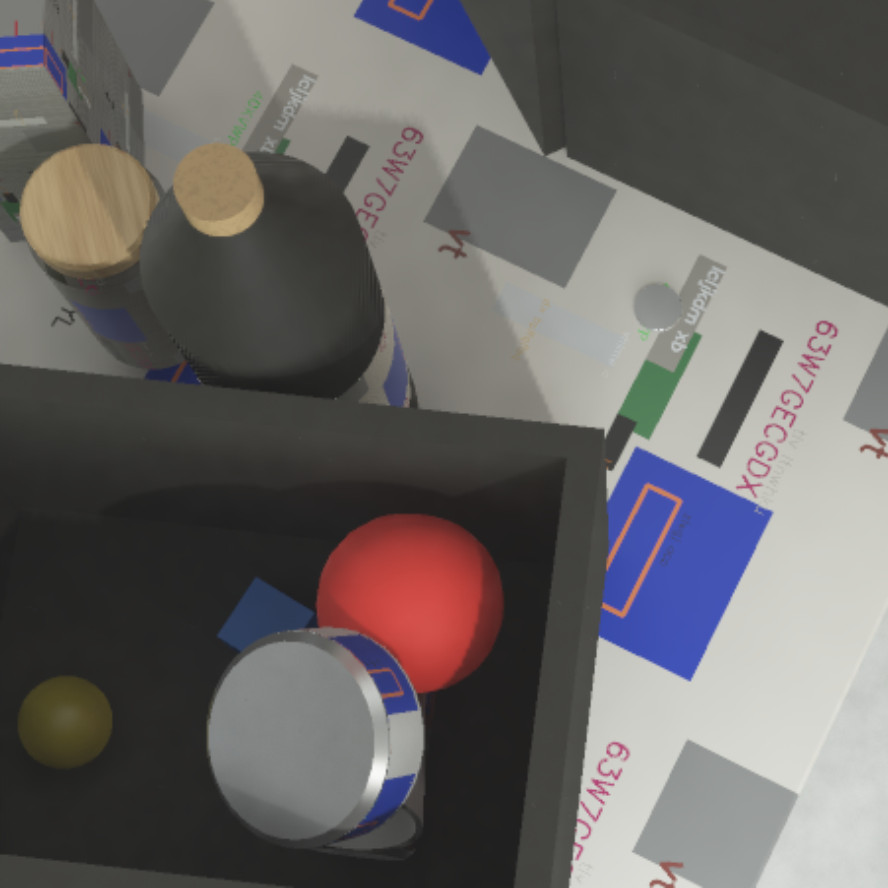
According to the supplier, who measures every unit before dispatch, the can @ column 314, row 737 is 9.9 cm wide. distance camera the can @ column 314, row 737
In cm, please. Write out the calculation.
Real span = 9.9 cm (as stated)
Edges: (207, 738), (424, 738)
Span in the image = 424 - 207 = 217 px
Focal length ≈ 2180 px
Distance from the camera = focal length × real span / span in the image = 2180 × 9.9 / 217 = 99.5 cm
